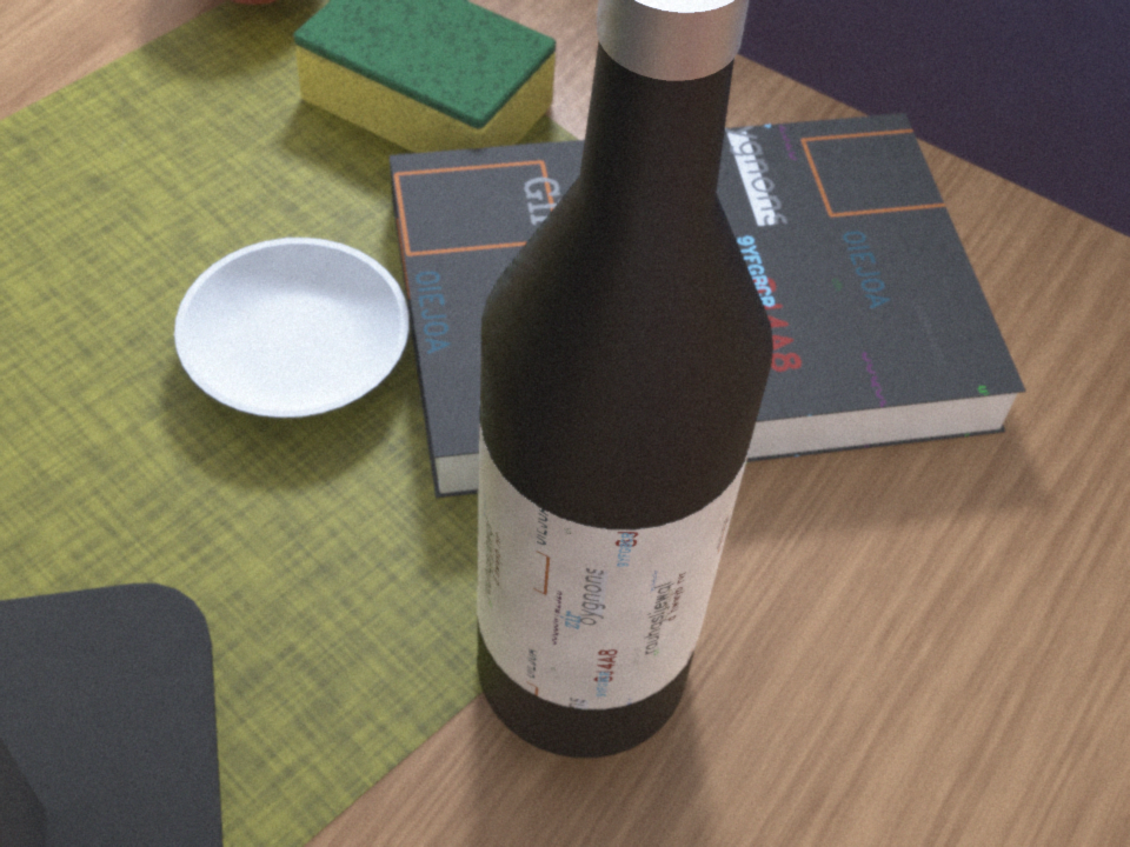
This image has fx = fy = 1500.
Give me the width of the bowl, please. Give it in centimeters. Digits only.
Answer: 9.1
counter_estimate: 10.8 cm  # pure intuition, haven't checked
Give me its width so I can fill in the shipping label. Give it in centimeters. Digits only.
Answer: 9.1
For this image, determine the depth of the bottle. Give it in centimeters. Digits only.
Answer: 35.9
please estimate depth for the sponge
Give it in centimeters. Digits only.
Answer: 65.9
